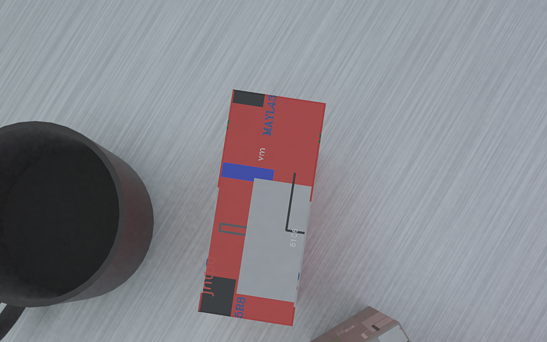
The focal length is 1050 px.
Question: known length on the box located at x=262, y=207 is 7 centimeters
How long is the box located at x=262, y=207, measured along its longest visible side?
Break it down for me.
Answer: Physical span = 7.0 cm (from the question)
Answer: 7.0 cm
